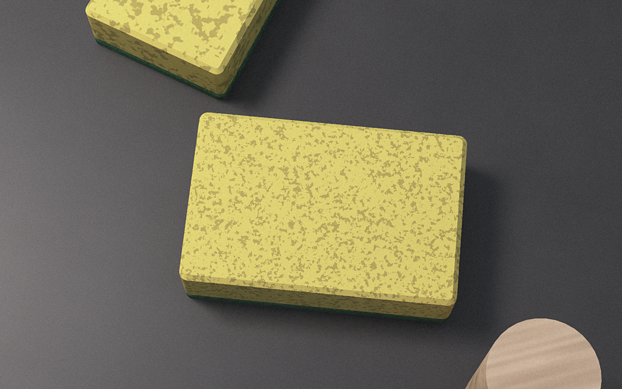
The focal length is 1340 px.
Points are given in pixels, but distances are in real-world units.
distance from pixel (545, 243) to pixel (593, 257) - 0.021 metres
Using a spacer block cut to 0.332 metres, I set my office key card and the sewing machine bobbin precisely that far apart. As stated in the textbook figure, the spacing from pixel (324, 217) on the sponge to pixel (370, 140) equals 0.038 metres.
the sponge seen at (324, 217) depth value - 0.538 metres
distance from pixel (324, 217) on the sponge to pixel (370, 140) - 0.038 metres
